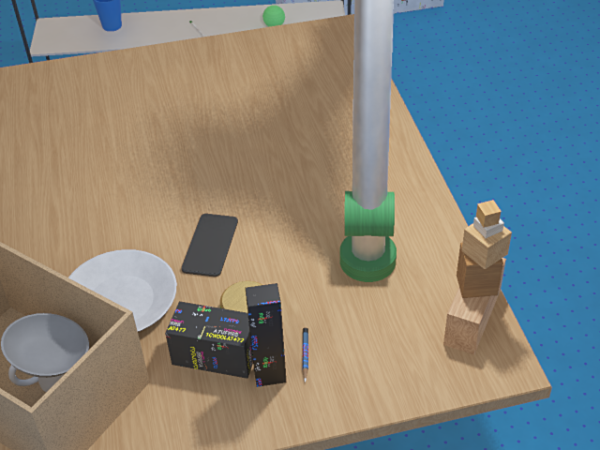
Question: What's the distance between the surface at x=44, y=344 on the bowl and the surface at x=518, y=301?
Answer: Roughly 134 centimeters in a straight line.

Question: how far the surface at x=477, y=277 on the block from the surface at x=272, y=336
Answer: That's roughly 33 centimeters.

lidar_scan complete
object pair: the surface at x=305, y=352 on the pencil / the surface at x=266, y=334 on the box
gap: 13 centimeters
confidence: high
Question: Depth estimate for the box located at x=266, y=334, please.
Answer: 127 centimeters from the camera.

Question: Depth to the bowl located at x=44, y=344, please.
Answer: Depth: 130 centimeters.

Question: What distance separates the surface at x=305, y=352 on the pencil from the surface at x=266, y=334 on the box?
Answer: I get 13 centimeters.

